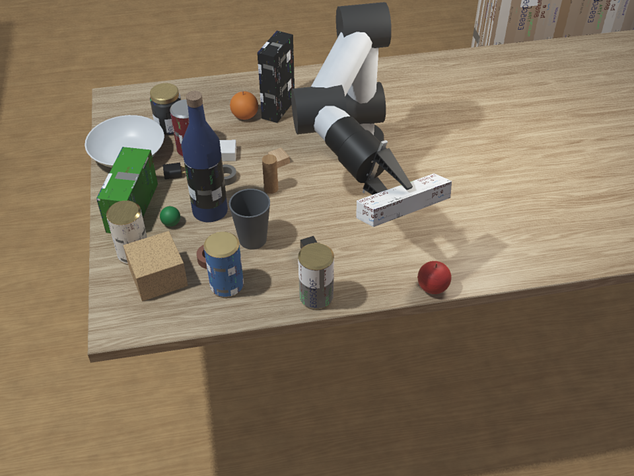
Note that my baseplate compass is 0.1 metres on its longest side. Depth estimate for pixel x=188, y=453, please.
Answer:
2.1 metres
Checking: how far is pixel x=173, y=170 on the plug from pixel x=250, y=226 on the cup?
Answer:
0.3 metres
